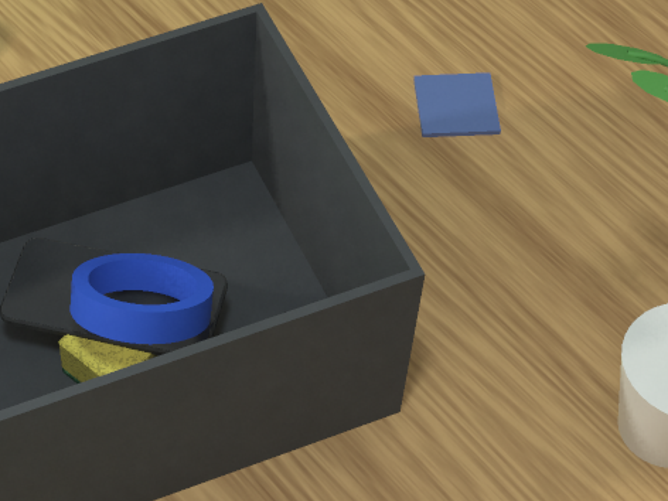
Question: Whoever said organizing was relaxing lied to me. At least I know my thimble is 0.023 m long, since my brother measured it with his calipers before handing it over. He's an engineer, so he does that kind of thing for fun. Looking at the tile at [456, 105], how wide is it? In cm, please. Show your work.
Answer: Depth ≈ 138.3 cm
Opposite edges: (417, 106), (494, 103)
Apparent size = sqrt((494 - 417)^2 + (106 - 103)^2) = 77 px
Focal length ≈ 1710 px
Physical size = depth * apparent size / focal length = 138.3 * 77 / 1710 = 6.2 cm
